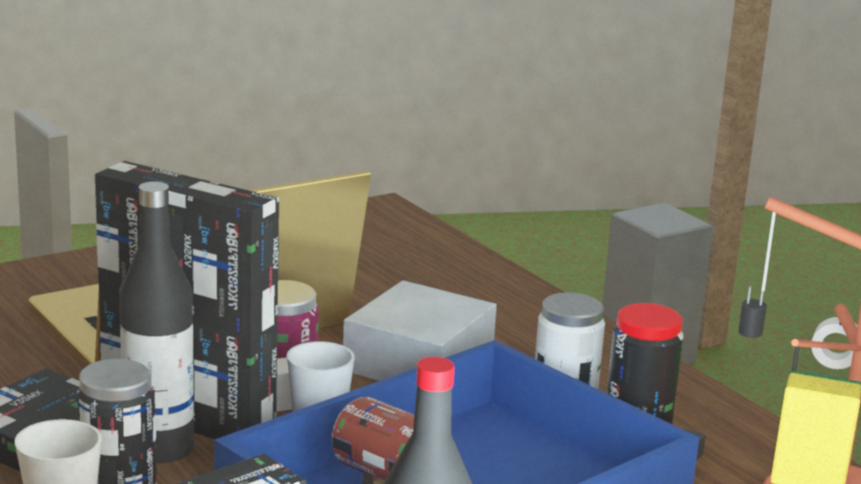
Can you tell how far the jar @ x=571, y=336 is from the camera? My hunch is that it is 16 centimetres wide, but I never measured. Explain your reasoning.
Real size ≈ 7.5 cm
Edge pixels: (536, 335), (602, 342)
Apparent size = sqrt((602 - 536)^2 + (342 - 335)^2) = 66 px
Focal length ≈ 1750 px
Distance from the camera = focal length * real size / apparent size = 1750 * 7.5 / 66 = 198.9 cm
